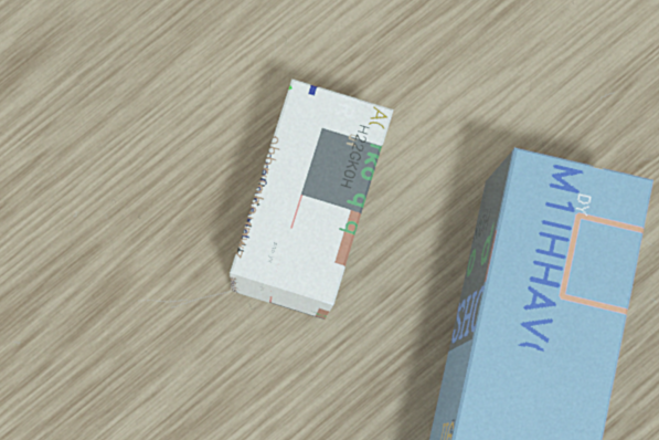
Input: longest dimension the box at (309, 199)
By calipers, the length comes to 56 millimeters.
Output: 56 millimeters
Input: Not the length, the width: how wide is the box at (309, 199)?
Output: 27 millimeters
